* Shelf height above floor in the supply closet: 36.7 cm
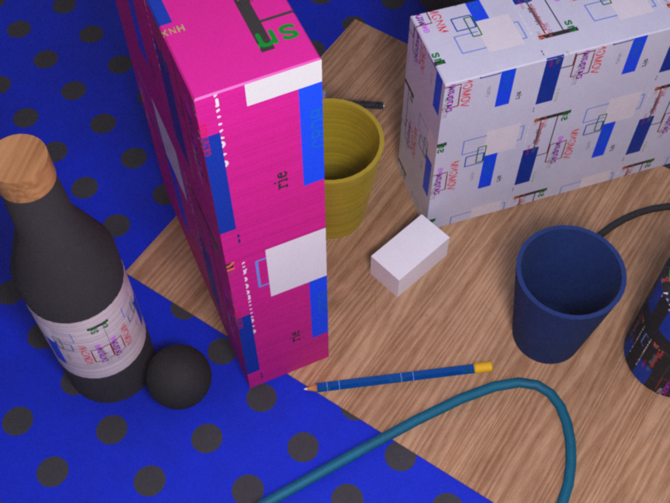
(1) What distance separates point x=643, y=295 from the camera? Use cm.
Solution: 69 cm
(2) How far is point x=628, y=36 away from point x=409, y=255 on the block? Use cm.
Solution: 20.5 cm
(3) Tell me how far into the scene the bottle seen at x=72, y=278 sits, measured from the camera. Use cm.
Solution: 52.5 cm
